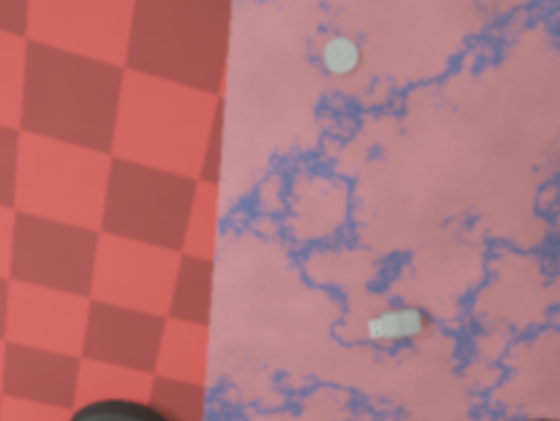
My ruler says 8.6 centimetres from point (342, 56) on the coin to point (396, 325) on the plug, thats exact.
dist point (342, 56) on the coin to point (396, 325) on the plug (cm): 8.6
